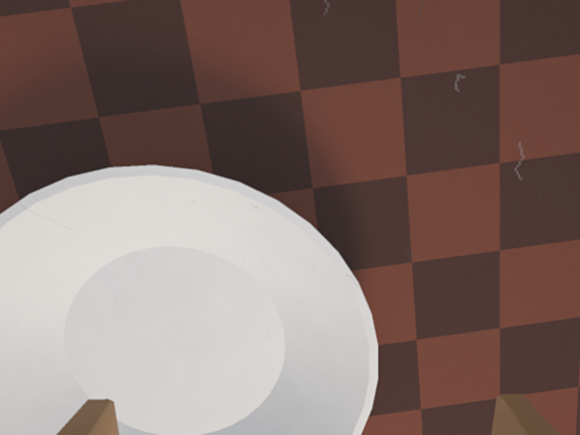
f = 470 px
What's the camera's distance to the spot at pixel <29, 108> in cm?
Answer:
15.4 cm
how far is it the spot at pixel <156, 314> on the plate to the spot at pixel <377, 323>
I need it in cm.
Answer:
8.2 cm
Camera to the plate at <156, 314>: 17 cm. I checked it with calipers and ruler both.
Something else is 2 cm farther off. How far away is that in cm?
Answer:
19 cm
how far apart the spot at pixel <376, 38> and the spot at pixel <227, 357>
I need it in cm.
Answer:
12.2 cm
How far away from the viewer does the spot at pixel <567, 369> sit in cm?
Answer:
18.6 cm
